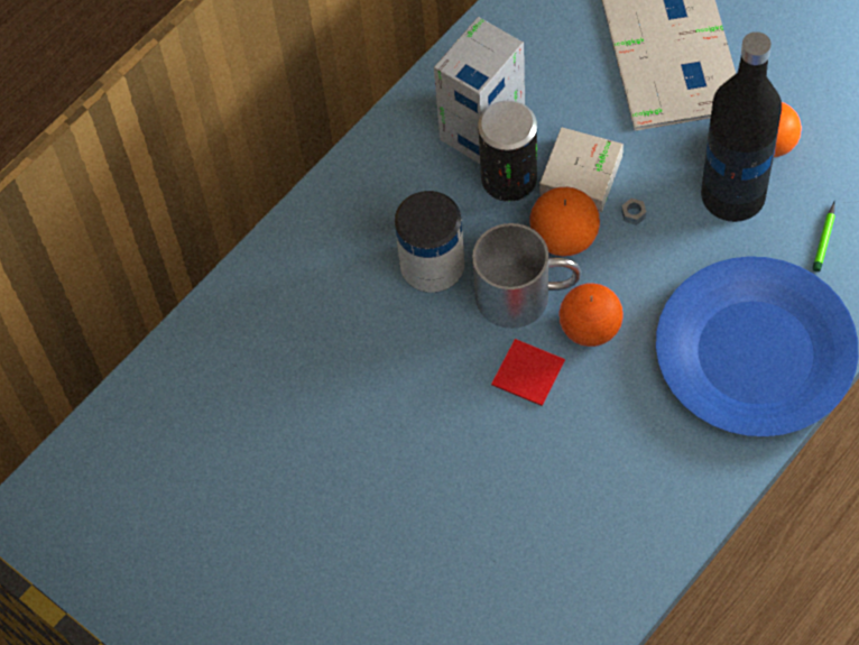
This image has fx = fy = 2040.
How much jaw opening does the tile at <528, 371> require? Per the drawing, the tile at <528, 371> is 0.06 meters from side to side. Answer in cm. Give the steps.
Actual size = 6.0 cm, as given
So the width is 6.0 cm.
